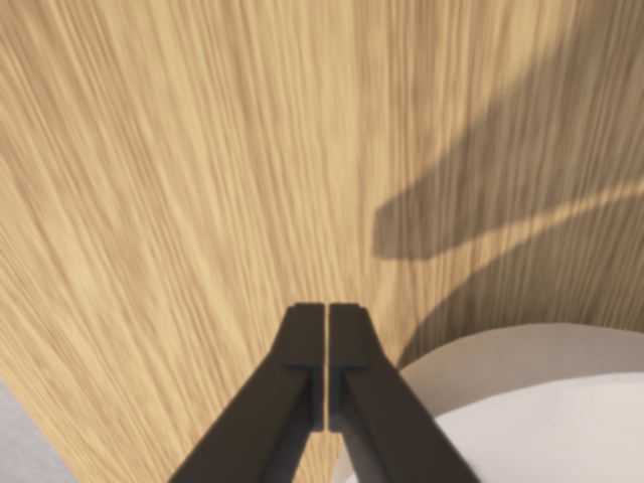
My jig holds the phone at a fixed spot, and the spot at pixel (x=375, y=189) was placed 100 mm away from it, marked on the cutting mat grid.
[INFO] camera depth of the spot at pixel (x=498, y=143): 93 mm
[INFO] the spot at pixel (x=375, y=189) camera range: 100 mm
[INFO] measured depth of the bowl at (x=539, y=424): 139 mm
